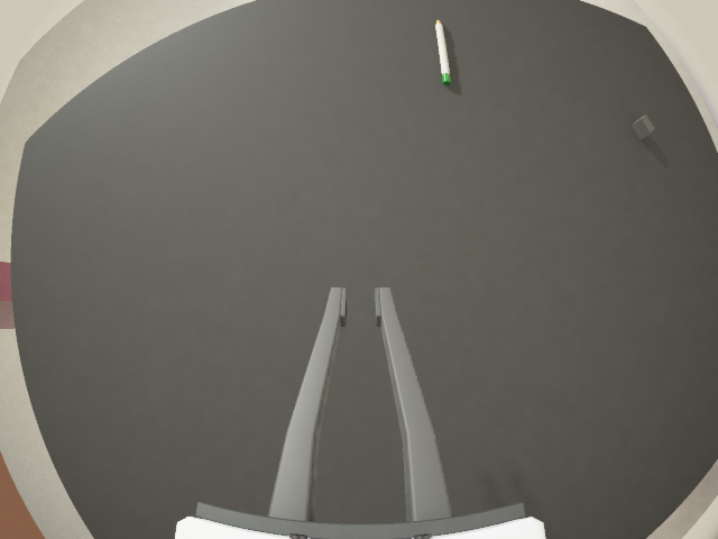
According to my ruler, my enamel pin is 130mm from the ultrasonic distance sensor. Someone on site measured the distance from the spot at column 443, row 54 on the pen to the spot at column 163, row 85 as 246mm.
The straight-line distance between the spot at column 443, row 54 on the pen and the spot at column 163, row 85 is 246mm.
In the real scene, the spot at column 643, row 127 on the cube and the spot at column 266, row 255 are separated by 371mm, point to point.
